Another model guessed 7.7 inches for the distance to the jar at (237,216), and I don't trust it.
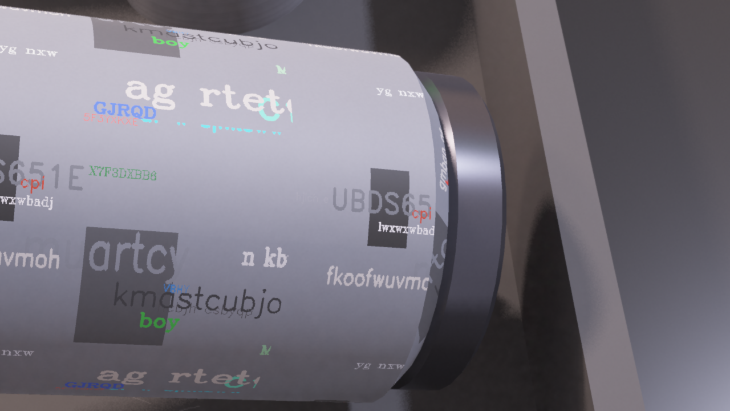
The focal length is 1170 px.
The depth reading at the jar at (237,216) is 9.7 inches.
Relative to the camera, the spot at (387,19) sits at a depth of 17.4 inches.
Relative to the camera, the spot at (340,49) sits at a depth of 11.3 inches.
